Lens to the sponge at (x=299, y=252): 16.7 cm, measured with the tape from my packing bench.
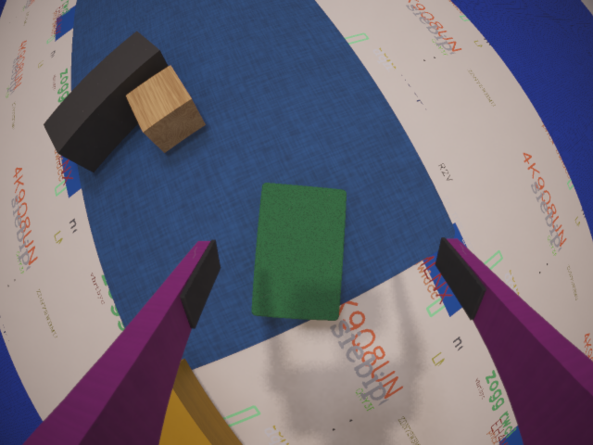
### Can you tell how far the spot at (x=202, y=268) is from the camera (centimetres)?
7.7 cm

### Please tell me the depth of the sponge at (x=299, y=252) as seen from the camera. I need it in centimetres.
16.7 cm

